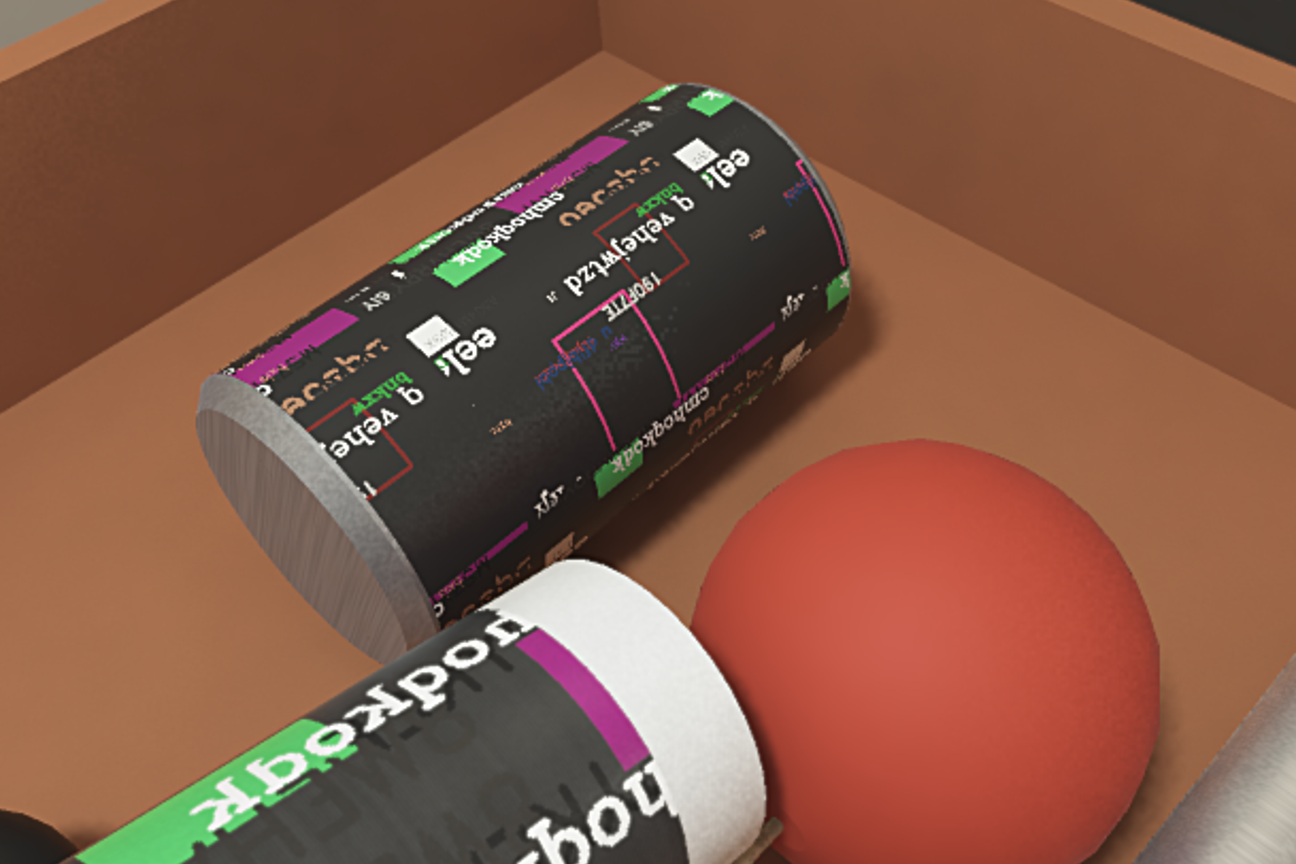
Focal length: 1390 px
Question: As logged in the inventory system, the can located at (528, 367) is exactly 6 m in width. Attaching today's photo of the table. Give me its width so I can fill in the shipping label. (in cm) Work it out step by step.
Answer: 6 m can't be right, so I'll go by the picture.
Depth ≈ 26.3 cm
Edge pixels: (450, 221), (630, 503)
Apparent span = √((630 − 450)² + (503 − 221)²) = 335 px
Physical span = depth × apparent span ÷ focal length = 26.3 × 335 ÷ 1390 = 6.3 cm
